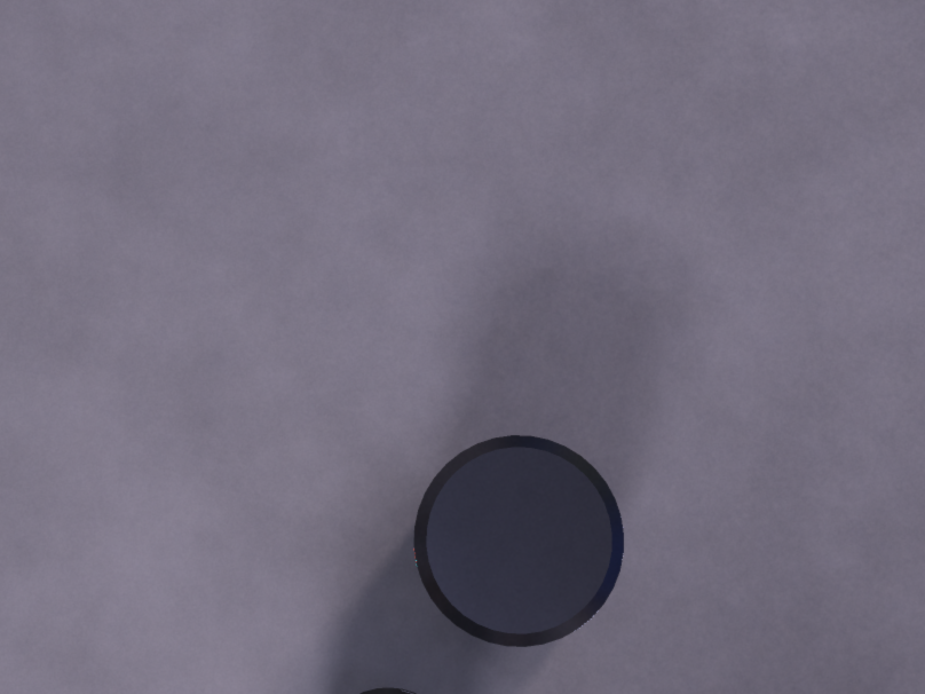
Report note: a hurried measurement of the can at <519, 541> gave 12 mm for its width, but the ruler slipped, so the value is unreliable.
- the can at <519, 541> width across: 65 mm
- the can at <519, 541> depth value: 709 mm
